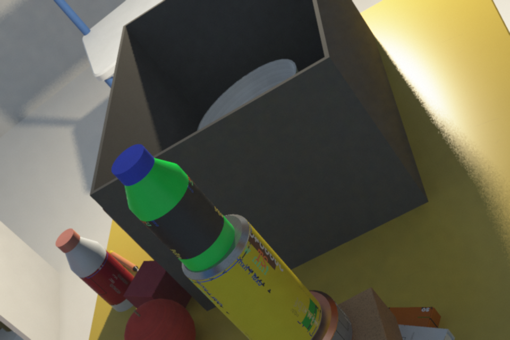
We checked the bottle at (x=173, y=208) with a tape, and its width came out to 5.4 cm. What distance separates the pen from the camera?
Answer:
Around 132.5 cm
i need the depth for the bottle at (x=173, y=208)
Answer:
Around 68.5 cm
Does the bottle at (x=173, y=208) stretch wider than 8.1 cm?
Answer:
No
